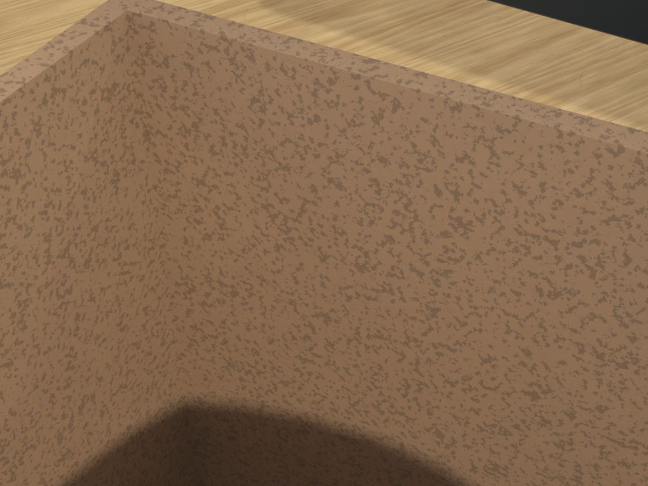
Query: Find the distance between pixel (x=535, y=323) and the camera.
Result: 0.234 meters.
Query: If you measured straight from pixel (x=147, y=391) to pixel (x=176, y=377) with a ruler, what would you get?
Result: 0.014 meters.
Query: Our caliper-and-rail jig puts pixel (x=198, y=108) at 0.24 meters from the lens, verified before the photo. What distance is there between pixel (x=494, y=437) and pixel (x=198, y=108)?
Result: 0.104 meters.
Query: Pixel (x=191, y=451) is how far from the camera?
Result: 0.33 meters.
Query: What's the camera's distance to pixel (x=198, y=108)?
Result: 0.24 meters.
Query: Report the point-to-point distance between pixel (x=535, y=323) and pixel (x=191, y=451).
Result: 0.141 meters.
